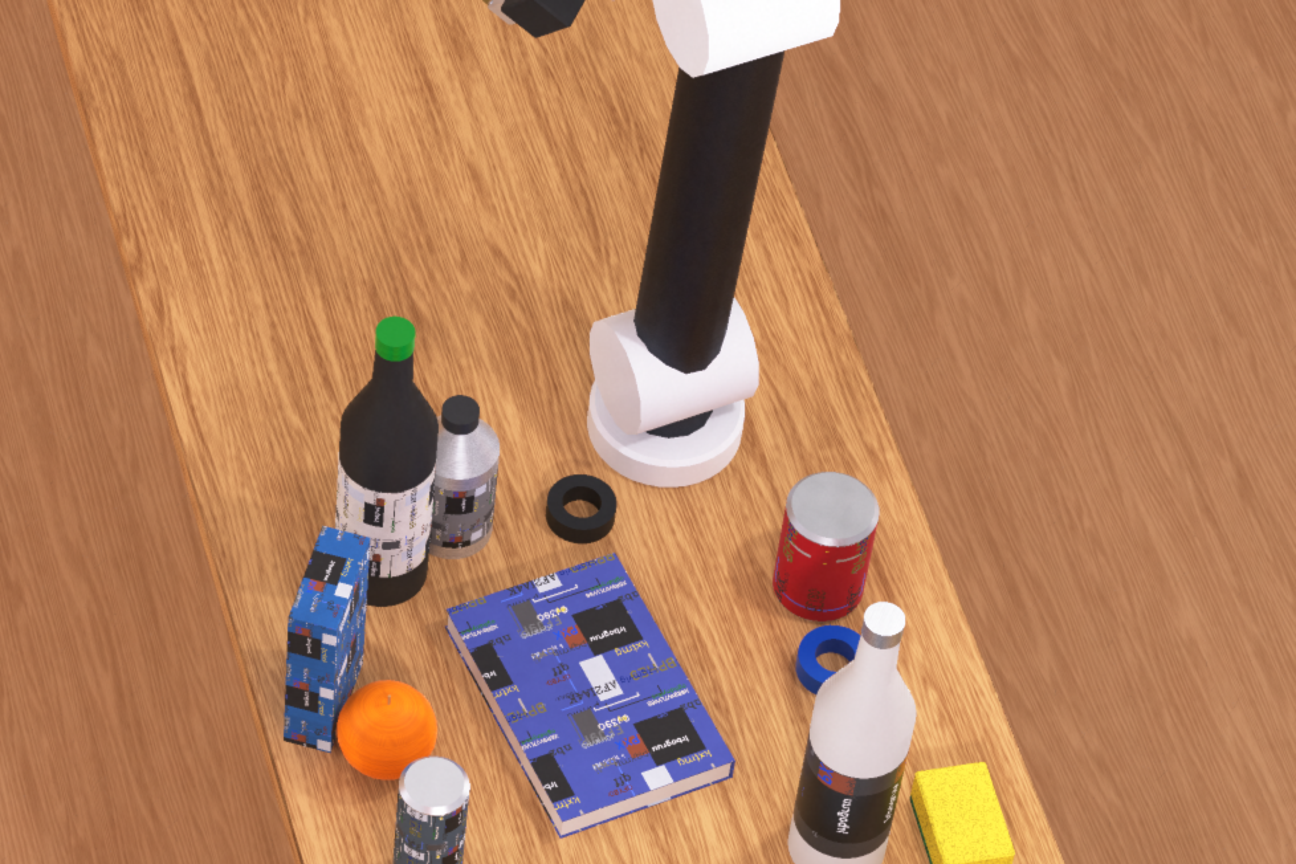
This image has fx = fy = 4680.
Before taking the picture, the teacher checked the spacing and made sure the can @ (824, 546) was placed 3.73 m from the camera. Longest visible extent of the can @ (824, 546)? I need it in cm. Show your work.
Distance = 373.0 cm (your figure)
Edges: (812, 620), (839, 473)
Apparent size = sqrt((839 - 812)^2 + (620 - 473)^2) = 149 px
Actual size = distance * apparent size / focal length = 373.0 * 149 / 4680 = 11.9 cm
